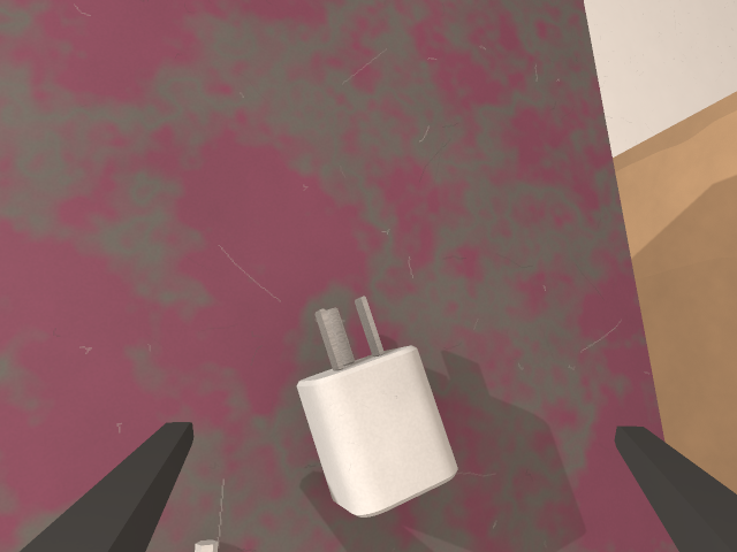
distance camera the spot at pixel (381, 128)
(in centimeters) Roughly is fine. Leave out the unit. 20
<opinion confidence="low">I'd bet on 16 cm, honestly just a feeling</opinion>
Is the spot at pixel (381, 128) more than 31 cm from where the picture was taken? nope
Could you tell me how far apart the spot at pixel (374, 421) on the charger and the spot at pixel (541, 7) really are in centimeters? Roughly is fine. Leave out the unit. 20
